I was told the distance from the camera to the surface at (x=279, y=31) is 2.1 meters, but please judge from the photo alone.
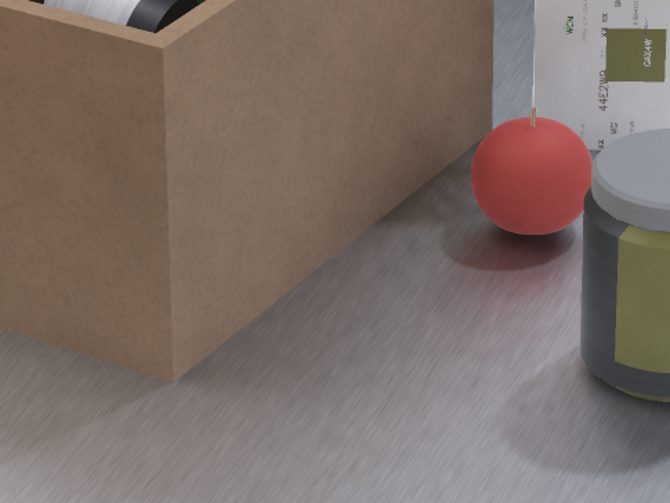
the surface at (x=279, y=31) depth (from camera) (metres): 1.69
